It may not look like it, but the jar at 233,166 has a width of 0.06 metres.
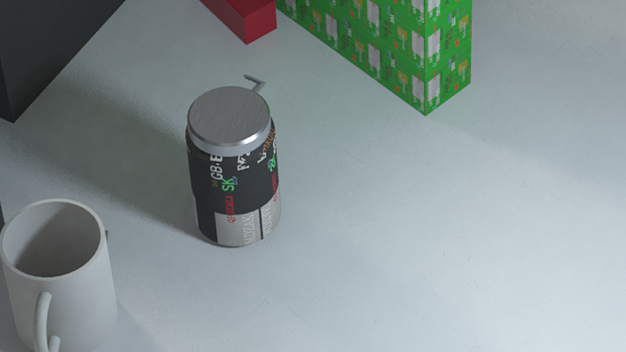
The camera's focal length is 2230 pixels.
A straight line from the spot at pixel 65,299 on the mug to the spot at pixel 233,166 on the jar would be 0.14 metres long.
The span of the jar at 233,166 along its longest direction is 0.12 metres.
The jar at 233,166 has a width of 0.06 metres.
